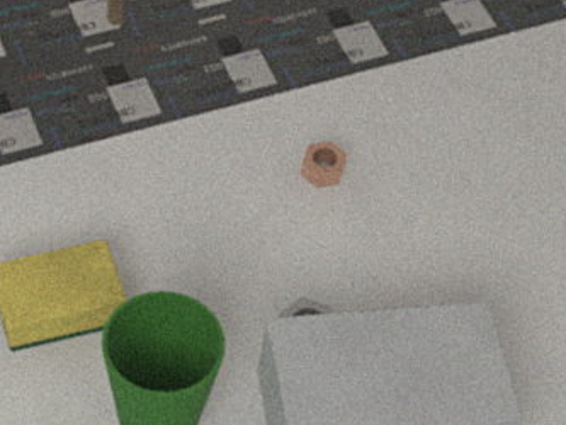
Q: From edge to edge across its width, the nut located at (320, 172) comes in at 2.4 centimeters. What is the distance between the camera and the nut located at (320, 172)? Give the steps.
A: True span ≈ 2.4 cm (as stated)
Edges: (303, 159), (343, 169)
Span in pixels = sqrt((343 - 303)^2 + (169 - 159)^2) = 41 px
Focal length ≈ 1320 px
Depth = focal length * true span / span in pixels = 1320 * 2.4 / 41 = 77.3 cm
